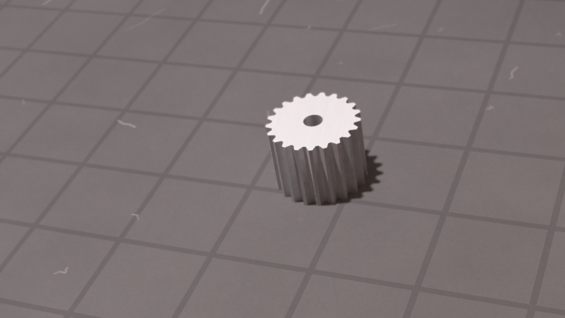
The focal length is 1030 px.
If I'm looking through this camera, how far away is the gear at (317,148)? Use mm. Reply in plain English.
I'd say 298 mm.

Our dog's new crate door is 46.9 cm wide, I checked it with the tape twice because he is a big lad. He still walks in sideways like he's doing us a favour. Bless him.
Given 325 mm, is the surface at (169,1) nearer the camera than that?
no

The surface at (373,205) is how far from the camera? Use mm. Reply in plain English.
I'd say 306 mm.

